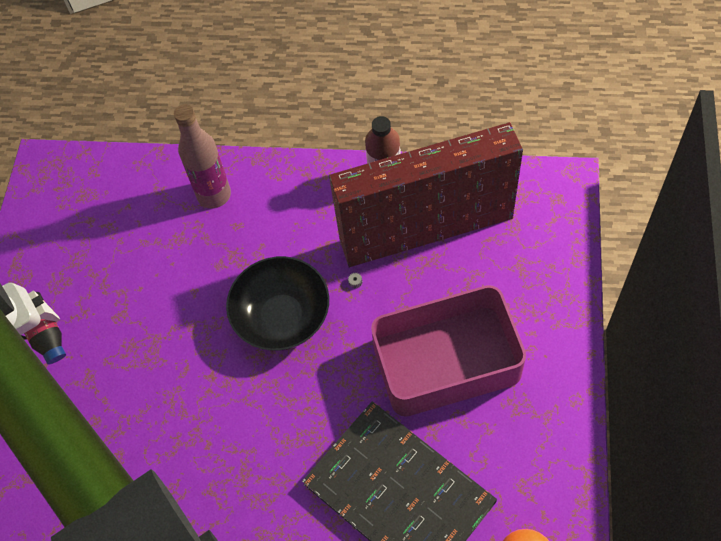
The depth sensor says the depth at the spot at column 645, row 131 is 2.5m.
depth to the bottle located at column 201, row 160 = 1.5m
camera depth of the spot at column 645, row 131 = 2.5m
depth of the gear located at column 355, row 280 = 1.5m
